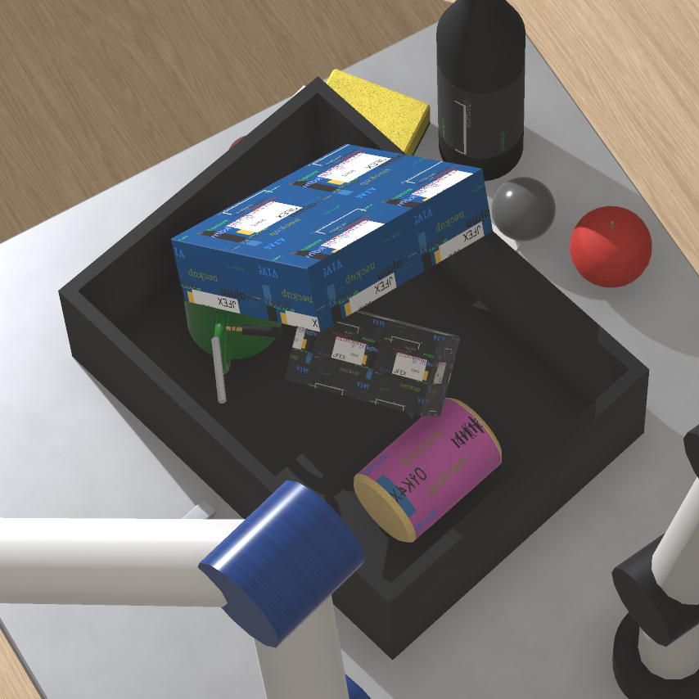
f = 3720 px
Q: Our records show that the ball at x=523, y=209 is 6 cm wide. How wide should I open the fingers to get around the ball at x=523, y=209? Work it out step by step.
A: Actual size = 6.0 cm (from the question)
No estimate is needed, so the answer is 6.0 cm.
